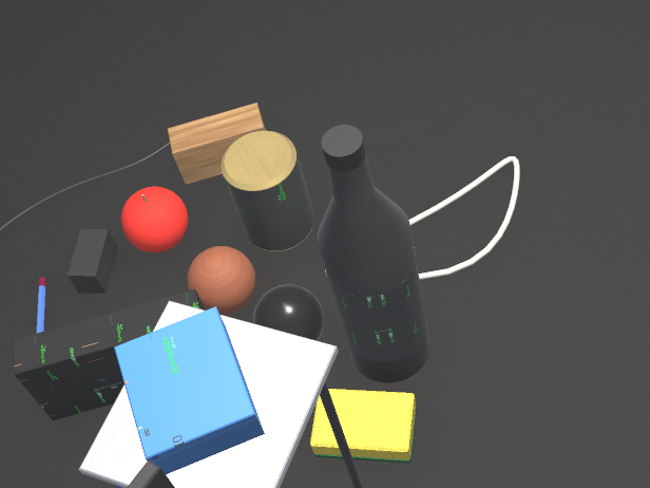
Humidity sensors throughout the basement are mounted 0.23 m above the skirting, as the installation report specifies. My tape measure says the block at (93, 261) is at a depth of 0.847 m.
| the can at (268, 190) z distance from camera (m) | 0.788 |
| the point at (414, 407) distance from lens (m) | 0.742 |
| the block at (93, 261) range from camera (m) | 0.847 |
